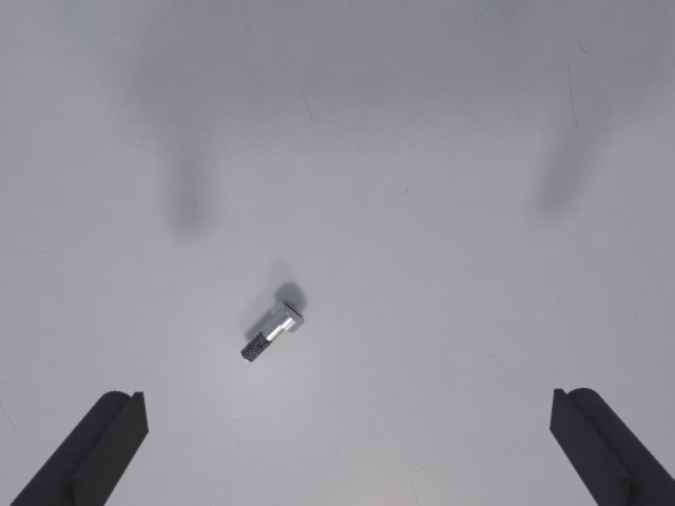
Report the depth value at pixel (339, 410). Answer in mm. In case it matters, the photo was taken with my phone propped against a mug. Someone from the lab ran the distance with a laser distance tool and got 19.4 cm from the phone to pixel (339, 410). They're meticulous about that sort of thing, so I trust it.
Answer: 194
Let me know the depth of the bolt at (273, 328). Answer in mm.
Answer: 173
